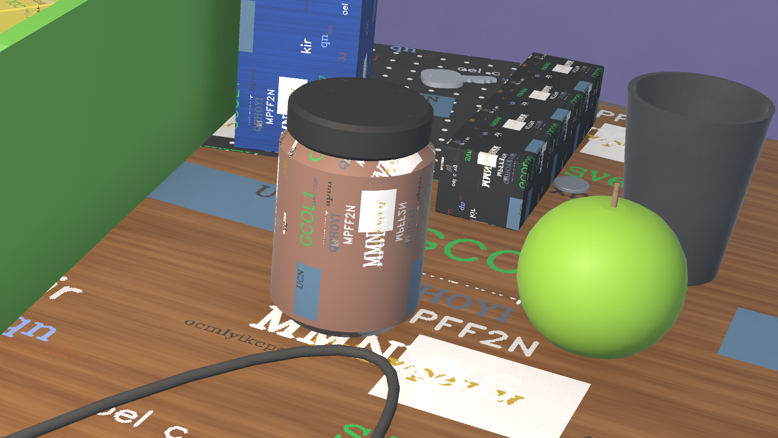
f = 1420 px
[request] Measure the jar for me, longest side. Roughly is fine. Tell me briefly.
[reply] Looks like 11 centimetres.
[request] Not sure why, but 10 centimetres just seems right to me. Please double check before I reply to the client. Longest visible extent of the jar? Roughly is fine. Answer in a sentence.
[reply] I make the jar about 11 centimetres.
